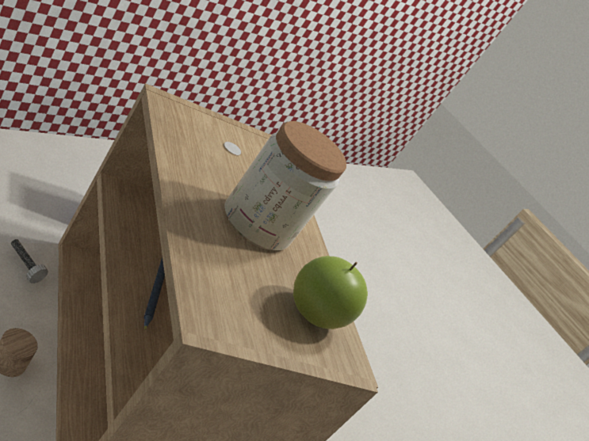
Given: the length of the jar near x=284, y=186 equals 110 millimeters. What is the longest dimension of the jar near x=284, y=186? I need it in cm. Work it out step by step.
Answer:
Physical span = 11.0 cm (from the question)
Answer: 11.0 cm
